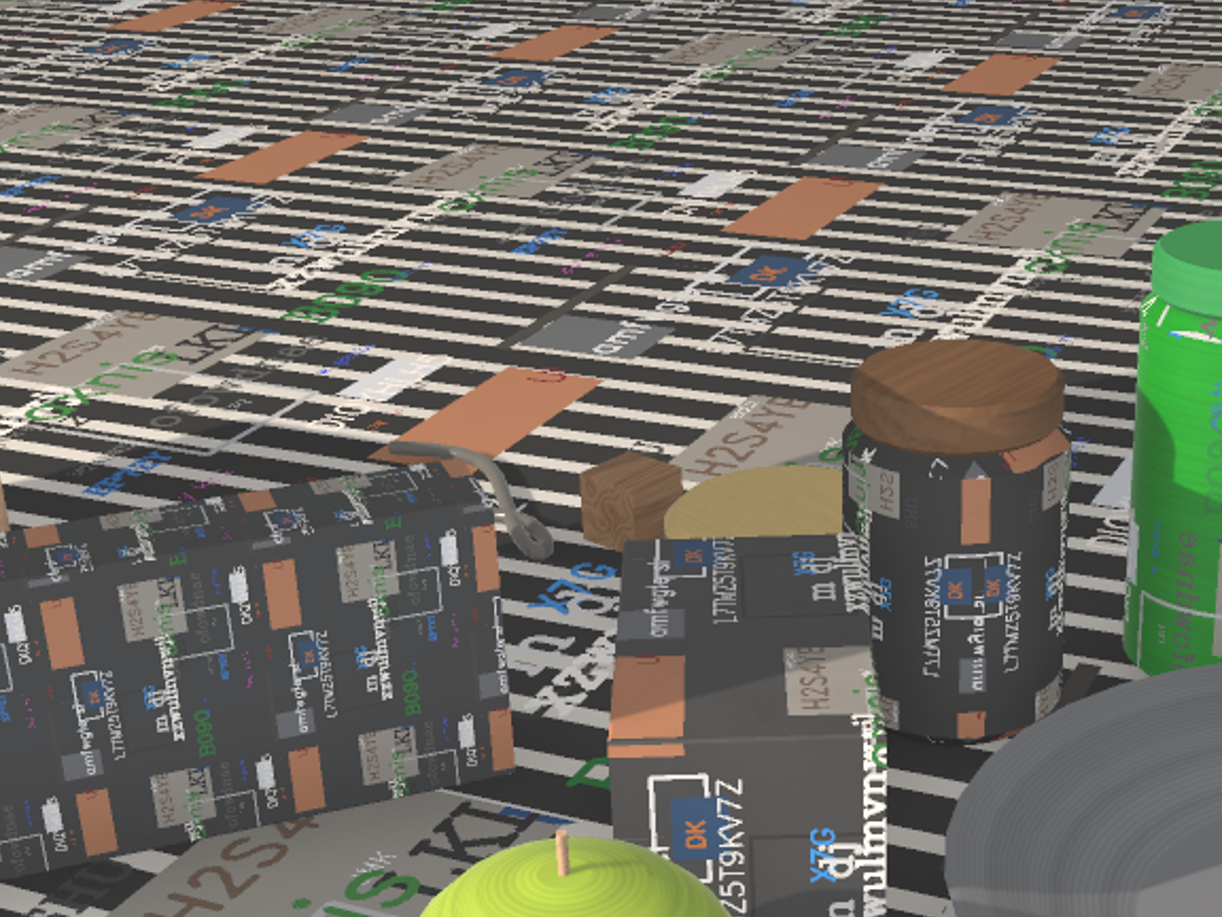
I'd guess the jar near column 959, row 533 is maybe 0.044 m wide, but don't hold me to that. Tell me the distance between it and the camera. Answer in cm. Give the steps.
Physical span ≈ 6.2 cm
Endpoints: (858, 542), (1066, 542)
Apparent span = 1066 − 858 = 208 px
Focal length ≈ 2230 px
Depth = focal length × physical span ÷ apparent span = 2230 × 6.2 ÷ 208 = 66.5 cm
